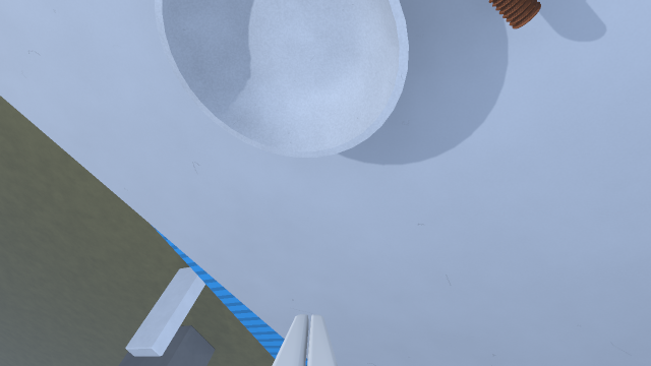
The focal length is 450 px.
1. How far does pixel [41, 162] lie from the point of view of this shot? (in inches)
The camera is 67.9 inches from pixel [41, 162].
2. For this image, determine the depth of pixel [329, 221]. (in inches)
Pixel [329, 221] sits about 9.3 inches away.
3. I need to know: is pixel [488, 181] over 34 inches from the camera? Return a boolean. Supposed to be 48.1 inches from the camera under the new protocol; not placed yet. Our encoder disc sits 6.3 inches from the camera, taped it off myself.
false
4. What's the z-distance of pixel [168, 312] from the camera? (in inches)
It's about 66.5 inches away.
